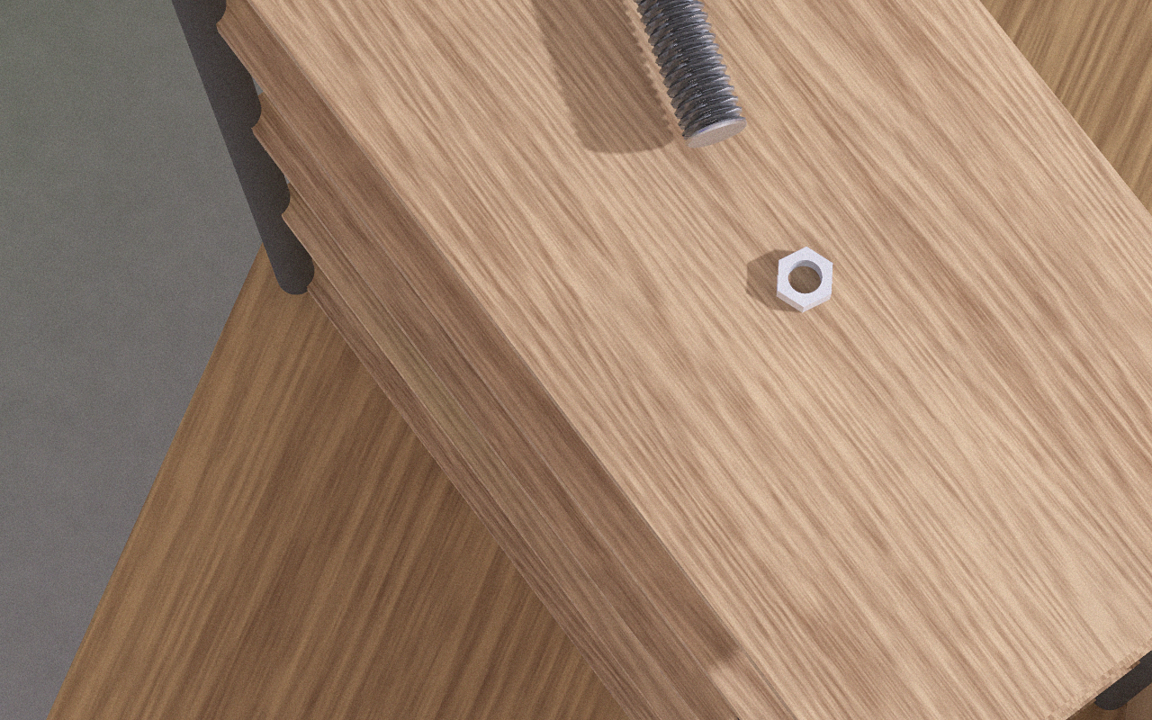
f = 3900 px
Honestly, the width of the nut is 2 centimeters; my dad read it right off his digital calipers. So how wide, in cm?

It's 2 centimetres, as stated.

